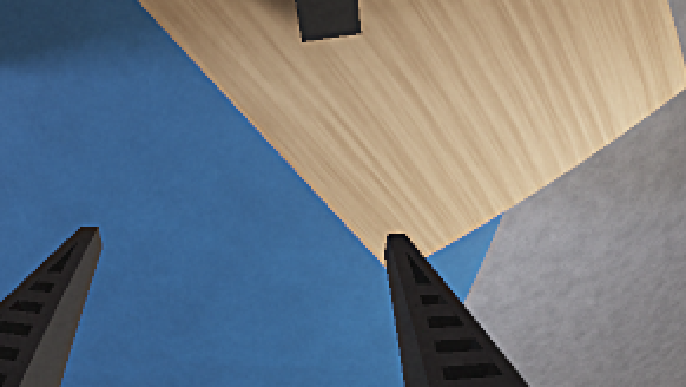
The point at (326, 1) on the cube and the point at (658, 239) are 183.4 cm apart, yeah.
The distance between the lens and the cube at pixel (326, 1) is 31.7 cm.
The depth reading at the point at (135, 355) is 57.8 cm.
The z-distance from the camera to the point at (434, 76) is 40.3 cm.
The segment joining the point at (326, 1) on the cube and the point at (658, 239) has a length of 183.4 cm.
